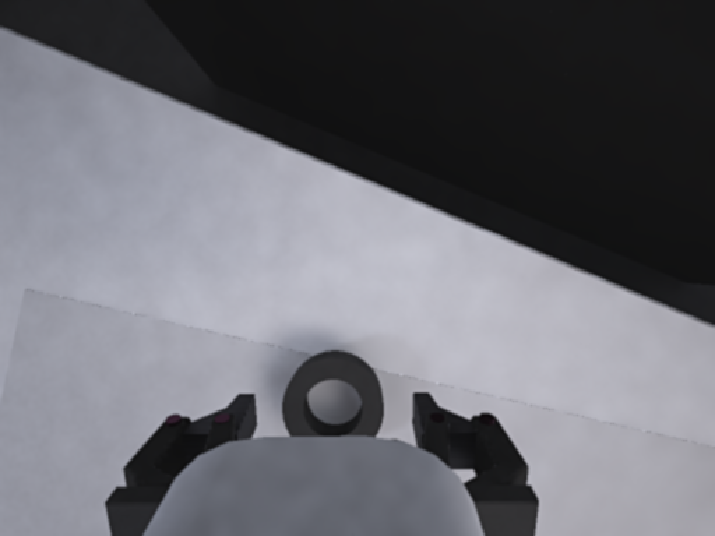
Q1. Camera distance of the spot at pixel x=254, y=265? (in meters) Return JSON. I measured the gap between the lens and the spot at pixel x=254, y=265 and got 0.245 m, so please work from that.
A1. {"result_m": 0.245}

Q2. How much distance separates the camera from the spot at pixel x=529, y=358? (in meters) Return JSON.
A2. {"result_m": 0.245}

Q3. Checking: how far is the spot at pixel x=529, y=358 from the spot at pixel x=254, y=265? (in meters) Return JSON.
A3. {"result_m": 0.169}

